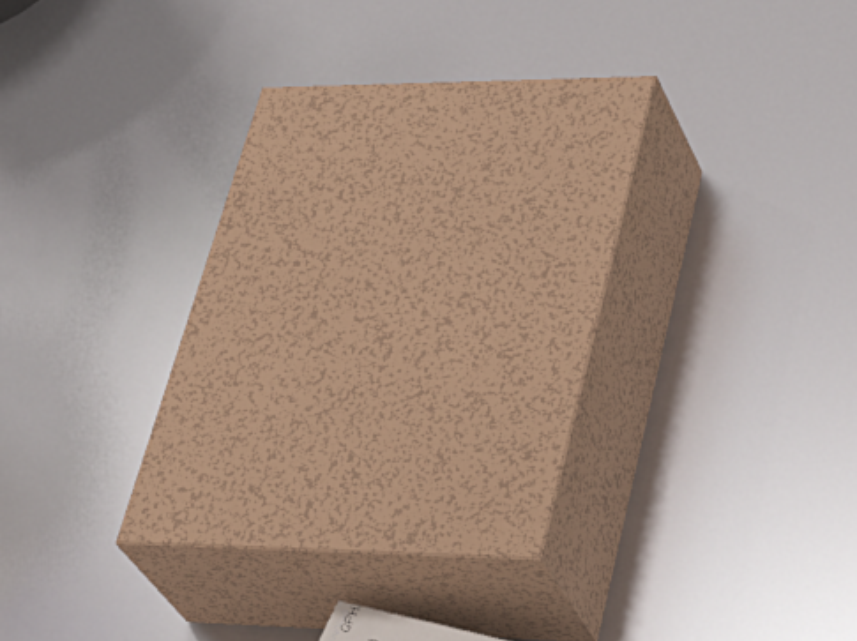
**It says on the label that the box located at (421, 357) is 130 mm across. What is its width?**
130 mm.

